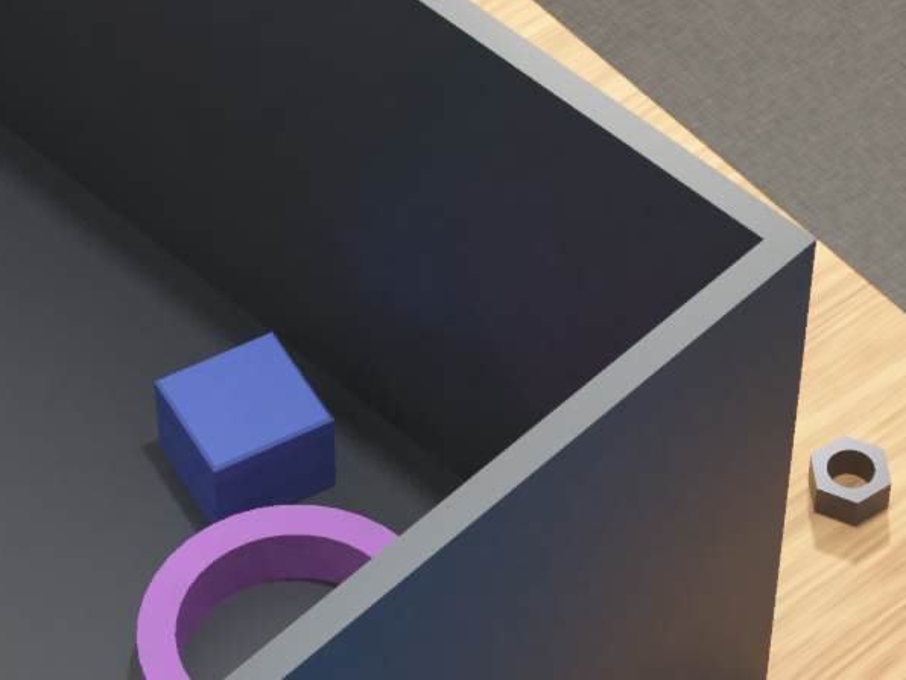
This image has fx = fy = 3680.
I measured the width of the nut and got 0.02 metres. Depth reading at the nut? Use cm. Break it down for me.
Real size = 2.0 cm (given)
Opposite edges: (811, 487), (888, 473)
Apparent size = sqrt((888 - 811)^2 + (487 - 473)^2) = 78 px
Depth = focal length * real size / apparent size = 3680 * 2.0 / 78 = 94.4 cm
